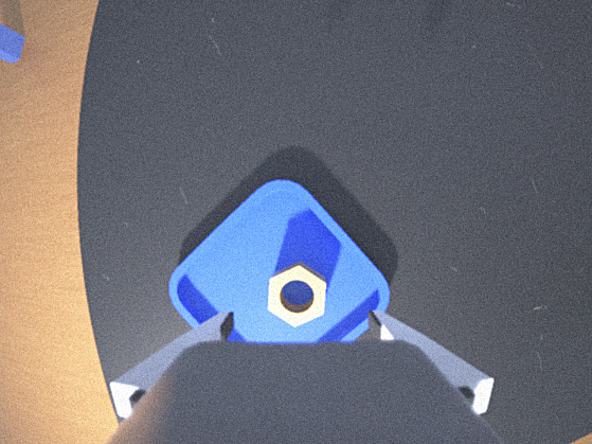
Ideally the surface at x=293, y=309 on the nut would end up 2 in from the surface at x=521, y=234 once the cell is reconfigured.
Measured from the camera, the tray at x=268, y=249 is 9 in away.
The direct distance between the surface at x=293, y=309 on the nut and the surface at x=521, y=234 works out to 8 in.
